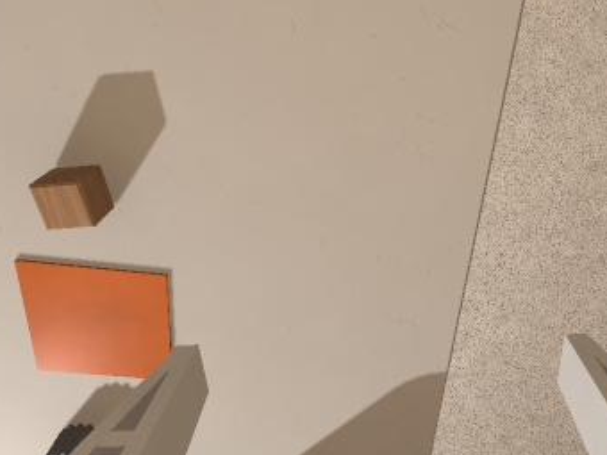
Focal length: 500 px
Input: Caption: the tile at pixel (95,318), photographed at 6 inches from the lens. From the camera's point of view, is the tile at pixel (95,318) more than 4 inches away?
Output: yes
